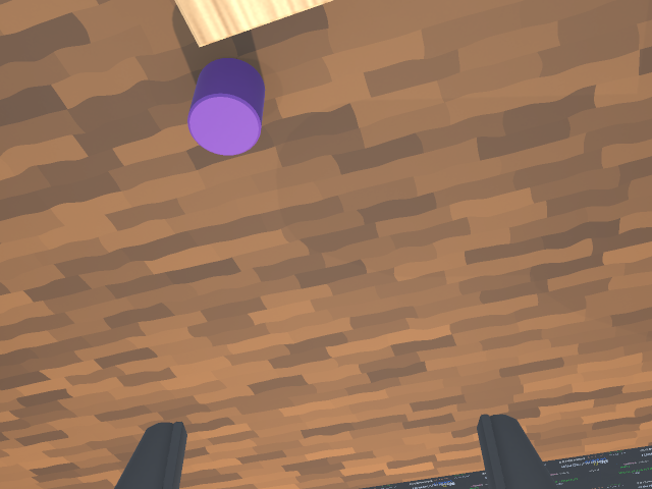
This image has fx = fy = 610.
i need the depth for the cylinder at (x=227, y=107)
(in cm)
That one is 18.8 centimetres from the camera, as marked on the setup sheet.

18.8 centimetres.

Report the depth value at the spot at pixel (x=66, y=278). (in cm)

About 27.6 centimetres.

